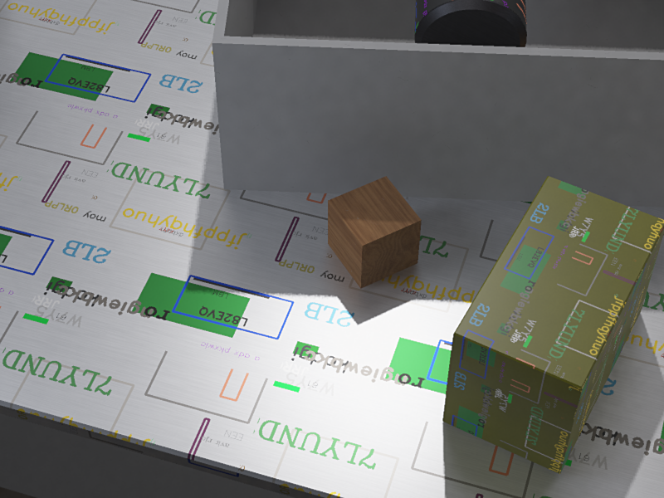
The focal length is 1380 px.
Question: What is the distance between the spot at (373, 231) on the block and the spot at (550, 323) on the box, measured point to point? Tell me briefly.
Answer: Looks like 134 mm.

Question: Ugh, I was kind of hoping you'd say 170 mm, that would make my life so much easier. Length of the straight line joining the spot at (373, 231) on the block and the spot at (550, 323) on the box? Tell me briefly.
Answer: ~134 mm

